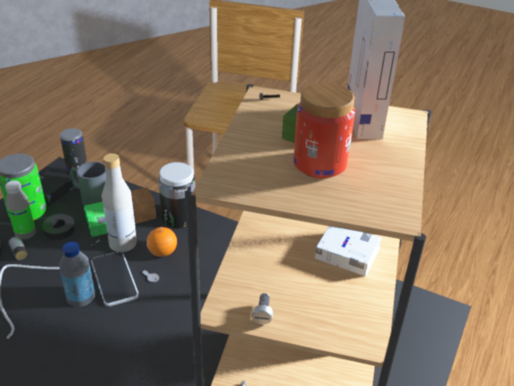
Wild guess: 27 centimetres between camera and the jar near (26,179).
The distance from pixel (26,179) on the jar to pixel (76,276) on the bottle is 30.7 centimetres.
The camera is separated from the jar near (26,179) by 136.4 centimetres.
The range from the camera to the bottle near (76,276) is 118.5 centimetres.
